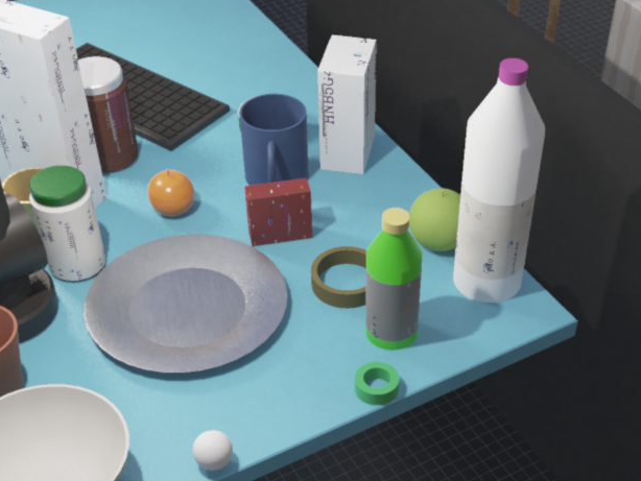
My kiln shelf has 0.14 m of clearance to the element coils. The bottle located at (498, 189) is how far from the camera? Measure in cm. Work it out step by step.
True span ≈ 8.6 cm
Opposite edges: (462, 176), (536, 183)
Span in the image = √((536 − 462)² + (183 − 176)²) = 74 px
Focal length ≈ 1060 px
Distance = focal length × true span / span in the image = 1060 × 8.6 / 74 = 123.2 cm
